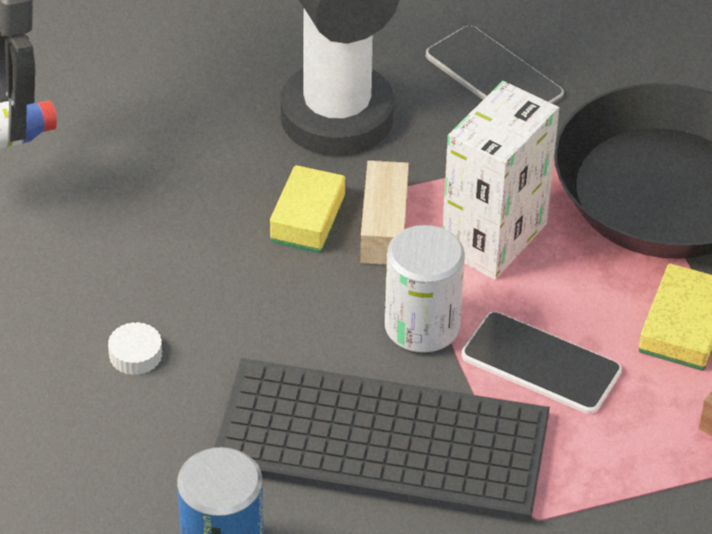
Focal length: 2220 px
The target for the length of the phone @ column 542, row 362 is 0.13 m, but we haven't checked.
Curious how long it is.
Approximately 0.14 m.
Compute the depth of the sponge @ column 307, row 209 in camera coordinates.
Approximately 2.27 m.
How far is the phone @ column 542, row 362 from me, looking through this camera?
Approximately 2.15 m.
